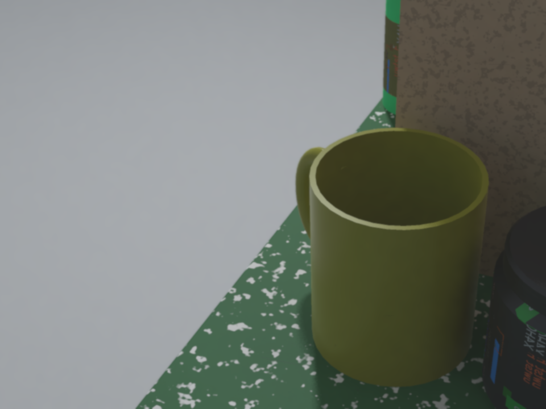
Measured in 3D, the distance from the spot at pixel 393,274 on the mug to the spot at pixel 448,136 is 10.9 cm.
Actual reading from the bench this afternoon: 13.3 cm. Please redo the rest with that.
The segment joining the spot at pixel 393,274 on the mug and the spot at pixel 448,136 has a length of 13.3 cm.
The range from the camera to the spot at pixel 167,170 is 246.1 cm.
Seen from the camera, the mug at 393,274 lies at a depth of 62.2 cm.
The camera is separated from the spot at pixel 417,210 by 72 cm.
